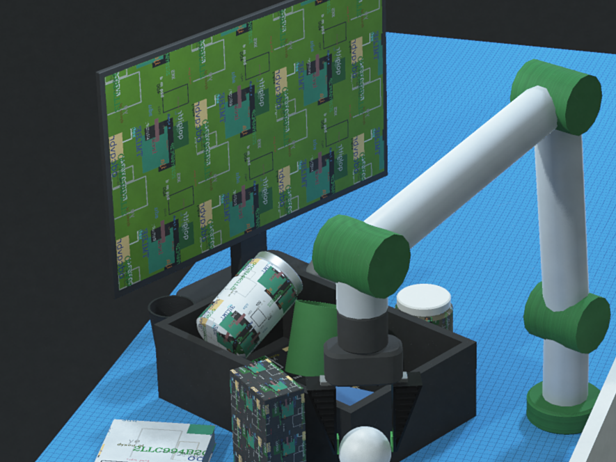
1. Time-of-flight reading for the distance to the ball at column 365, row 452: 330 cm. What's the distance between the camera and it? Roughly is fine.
That's 330 cm.
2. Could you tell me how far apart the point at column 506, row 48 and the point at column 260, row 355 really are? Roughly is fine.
Straight line: 135 cm.
